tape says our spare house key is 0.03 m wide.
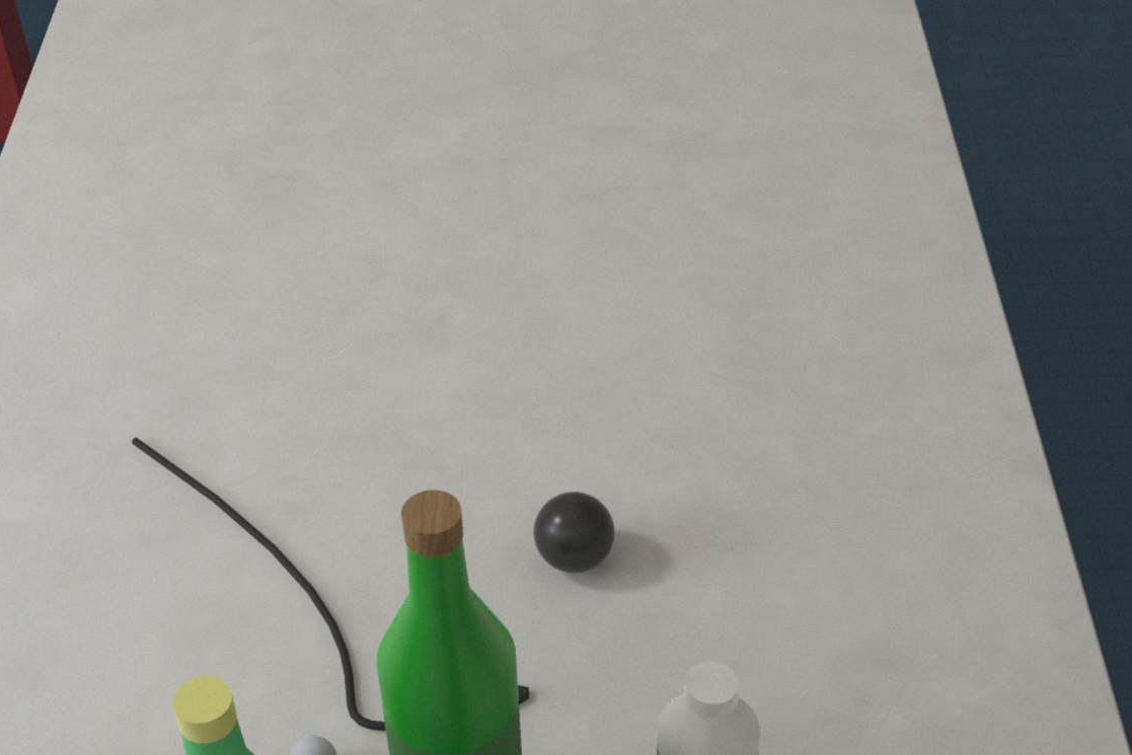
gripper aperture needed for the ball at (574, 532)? about 0.06 m
